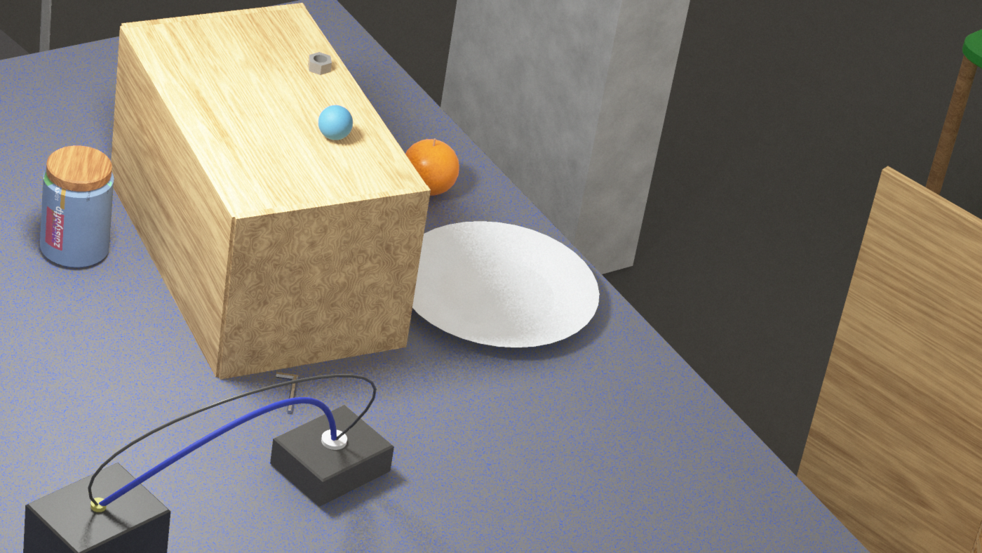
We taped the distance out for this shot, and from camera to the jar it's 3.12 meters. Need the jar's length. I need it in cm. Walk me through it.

Depth = 312.0 cm (your figure)
Edge pixels: (74, 267), (79, 146)
Size in the image = √((79 - 74)² + (267 - 146)²) = 121 px
Focal length ≈ 2670 px
Physical size = depth · size in the image / focal length = 312.0 · 121 / 2670 = 14.1 cm
